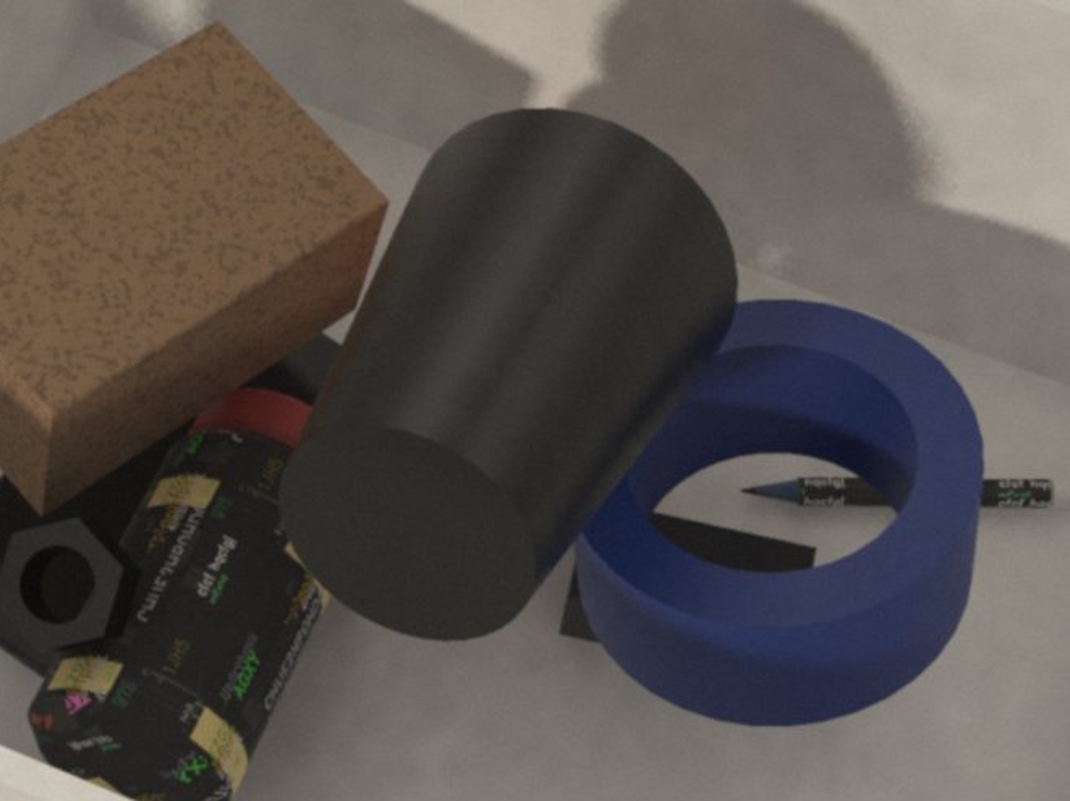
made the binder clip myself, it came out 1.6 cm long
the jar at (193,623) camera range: 62.1 cm
